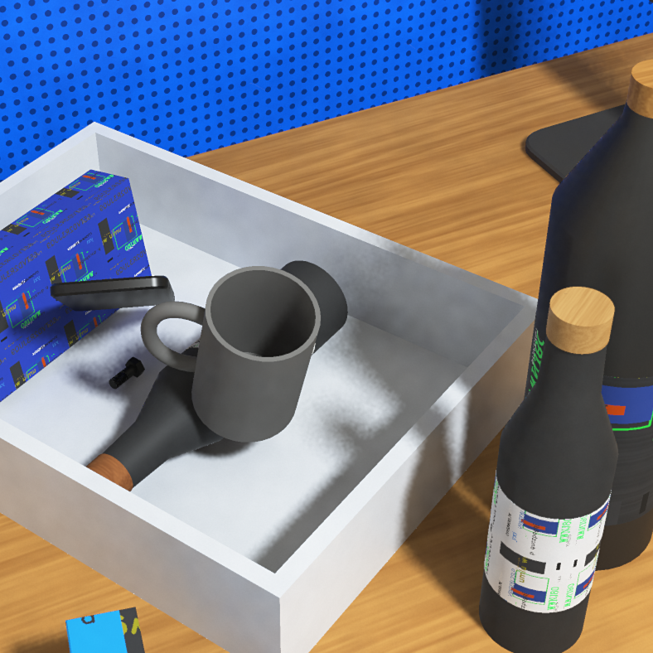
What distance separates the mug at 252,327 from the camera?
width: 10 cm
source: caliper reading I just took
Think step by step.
Actual span = 10.0 cm, as given
Opposite edges: (192, 388), (313, 295)
Apparent span = sqrt((313 - 192)^2 + (388 - 295)^2) = 153 px
Focal length: about 1380 px
Depth = focal length * actual span / apparent span = 1380 * 10.0 / 153 = 90.2 cm
